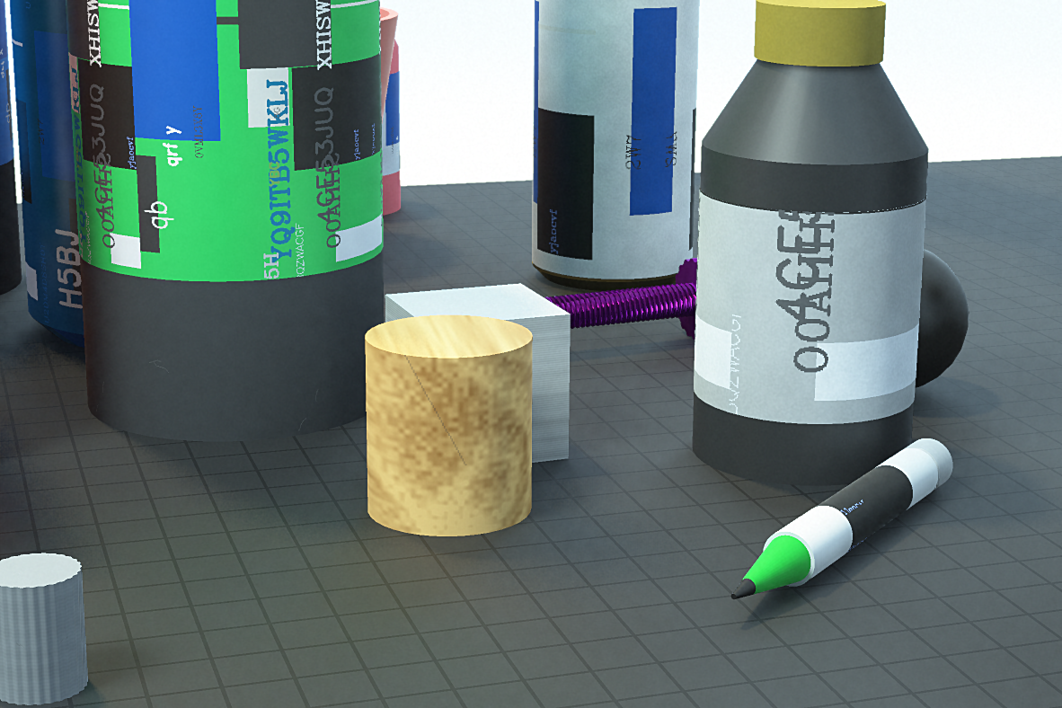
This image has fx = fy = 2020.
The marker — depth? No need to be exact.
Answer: approximately 42 cm
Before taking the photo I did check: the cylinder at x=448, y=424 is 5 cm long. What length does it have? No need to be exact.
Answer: 5 cm
